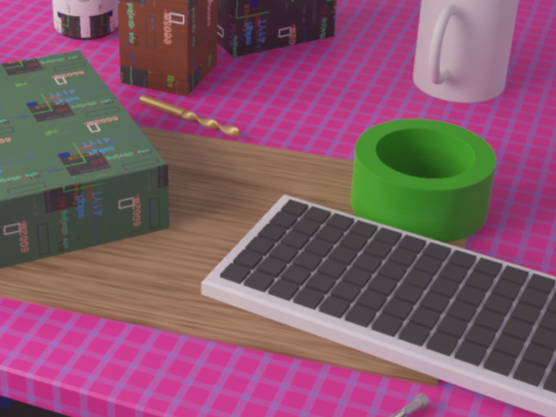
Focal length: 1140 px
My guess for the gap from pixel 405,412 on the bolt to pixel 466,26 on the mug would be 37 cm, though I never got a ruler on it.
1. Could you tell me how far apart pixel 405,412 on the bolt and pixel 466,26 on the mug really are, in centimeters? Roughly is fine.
44
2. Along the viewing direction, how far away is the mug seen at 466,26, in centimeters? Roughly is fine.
103
